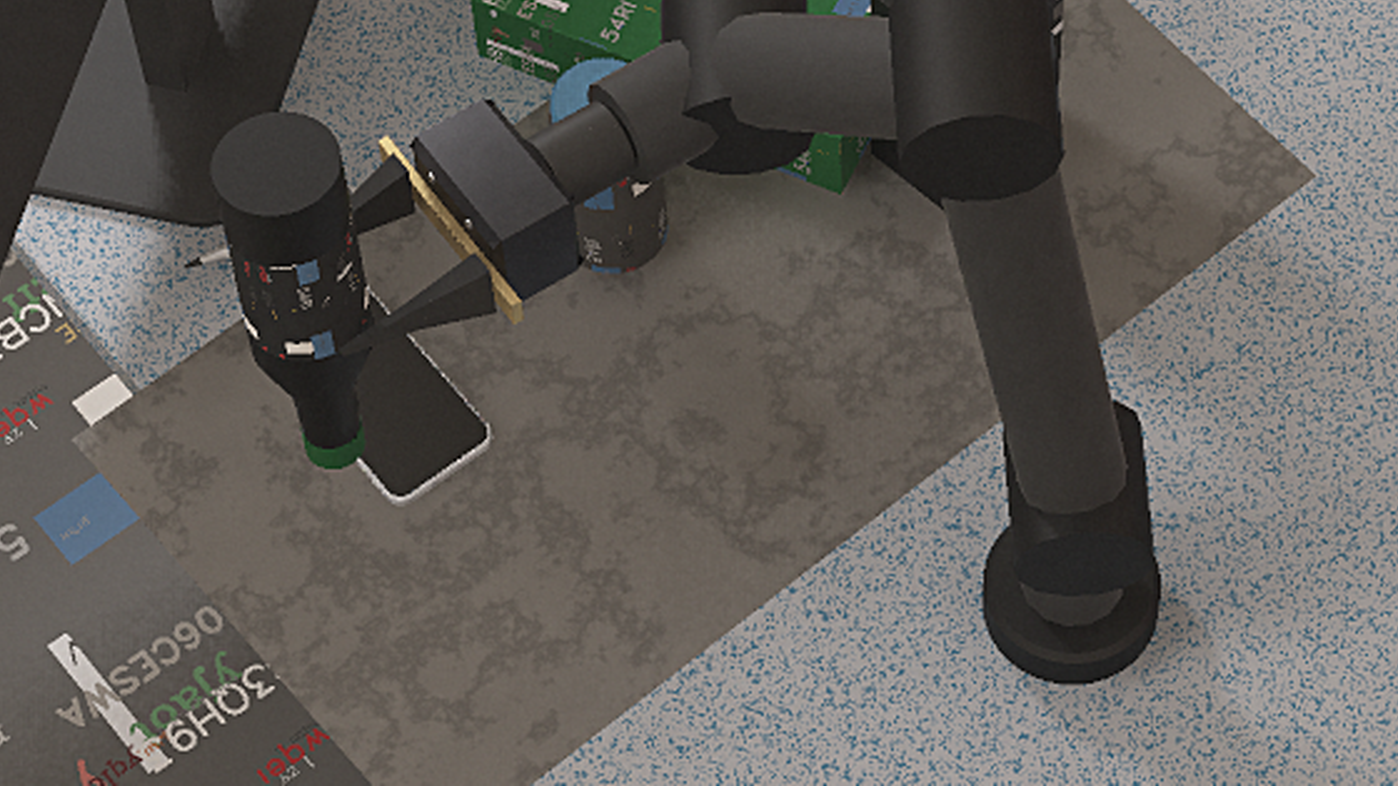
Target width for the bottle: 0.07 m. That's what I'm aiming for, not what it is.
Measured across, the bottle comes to 0.06 m.
